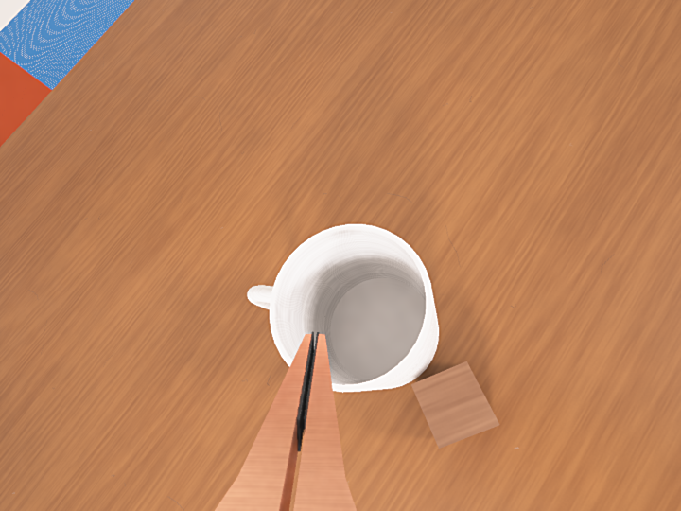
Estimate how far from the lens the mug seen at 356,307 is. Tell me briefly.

Around 263 millimetres.

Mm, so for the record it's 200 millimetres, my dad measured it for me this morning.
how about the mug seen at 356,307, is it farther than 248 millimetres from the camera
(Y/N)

N.

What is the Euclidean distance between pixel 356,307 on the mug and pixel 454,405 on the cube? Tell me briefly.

It comes to 75 millimetres.

